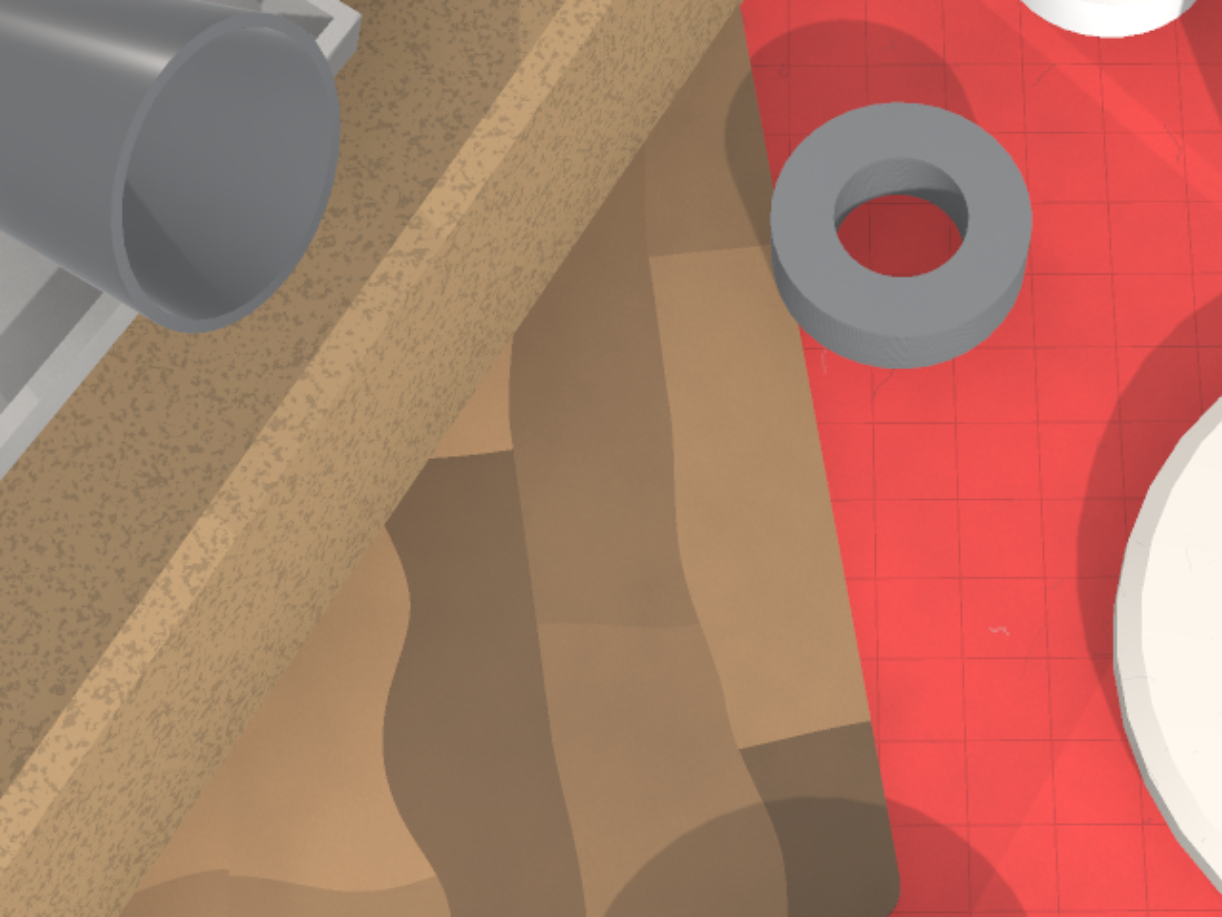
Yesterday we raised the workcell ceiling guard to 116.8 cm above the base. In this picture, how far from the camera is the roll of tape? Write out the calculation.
Actual size ≈ 6.1 cm
Edges: (772, 235), (1030, 235)
Size in pixels = 1030 - 772 = 258 px
Focal length ≈ 2710 px
Distance = focal length * actual size / size in pixels = 2710 * 6.1 / 258 = 64.1 cm
